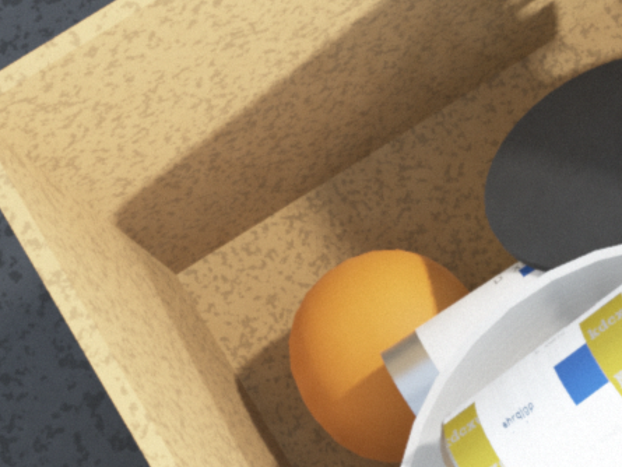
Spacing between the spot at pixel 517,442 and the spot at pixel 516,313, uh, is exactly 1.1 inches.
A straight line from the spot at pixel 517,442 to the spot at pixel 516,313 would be 1.1 inches long.
